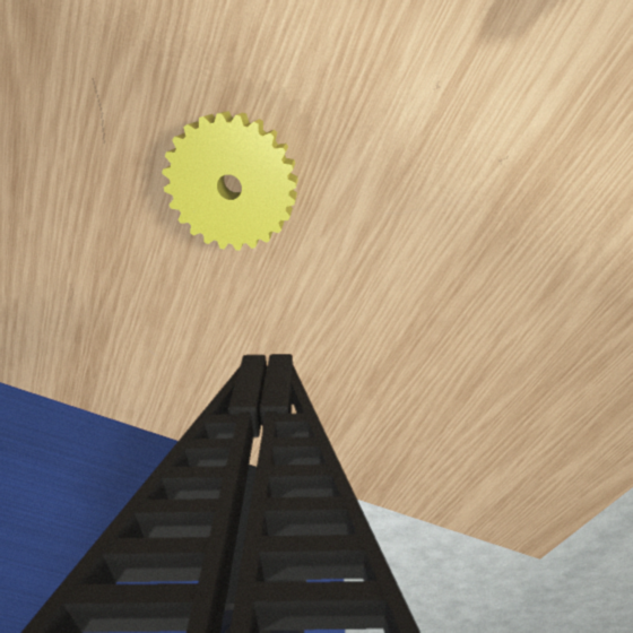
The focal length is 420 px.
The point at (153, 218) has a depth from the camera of 8 inches.
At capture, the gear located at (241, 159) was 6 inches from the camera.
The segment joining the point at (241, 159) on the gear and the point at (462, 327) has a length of 5 inches.
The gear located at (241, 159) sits 6 inches from the camera.
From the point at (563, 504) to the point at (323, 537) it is 10 inches.
